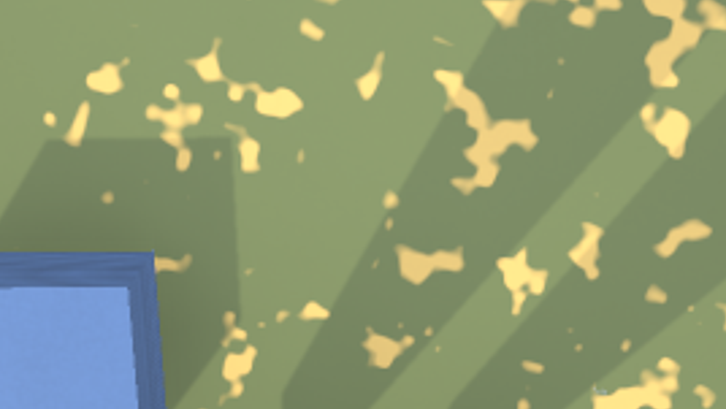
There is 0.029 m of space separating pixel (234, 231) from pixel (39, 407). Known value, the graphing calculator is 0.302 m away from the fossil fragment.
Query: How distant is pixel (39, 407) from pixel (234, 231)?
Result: I get 0.029 m.
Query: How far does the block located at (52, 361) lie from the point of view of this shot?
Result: The depth is 0.104 m.
